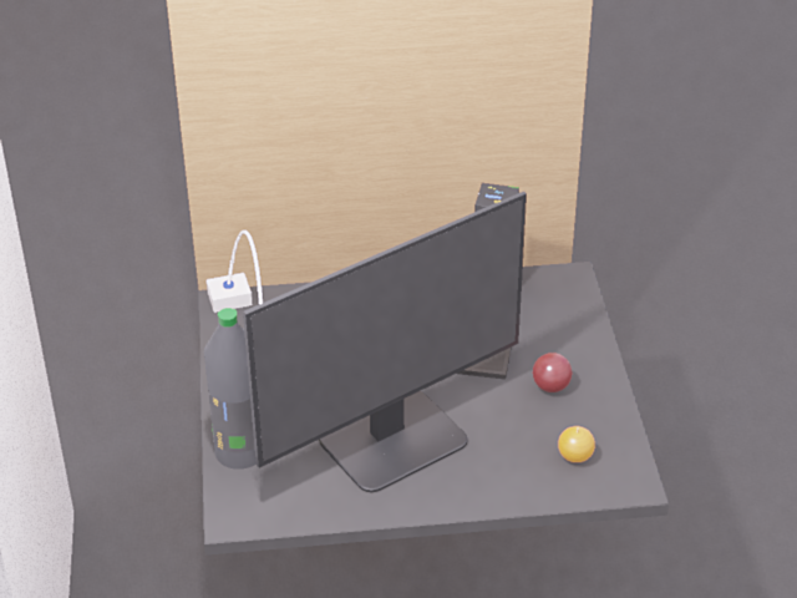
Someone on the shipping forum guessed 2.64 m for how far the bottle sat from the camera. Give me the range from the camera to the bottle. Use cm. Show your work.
Real span ~ 6.8 cm
Opposite edges: (208, 390), (248, 387)
Apparent span = sqrt((248 - 208)**2 + (390 - 387)**2) = 40 px
Focal length ~ 1620 px
Depth = focal length * real span / apparent span = 1620 * 6.8 / 40 = 275.4 cm
